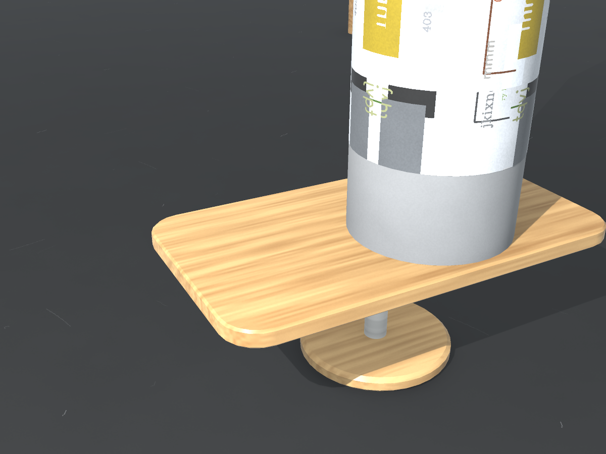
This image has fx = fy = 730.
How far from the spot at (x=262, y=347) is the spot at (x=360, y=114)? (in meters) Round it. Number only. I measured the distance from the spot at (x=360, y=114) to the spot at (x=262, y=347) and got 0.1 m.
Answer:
0.1
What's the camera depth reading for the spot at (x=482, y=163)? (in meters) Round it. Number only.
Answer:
0.28
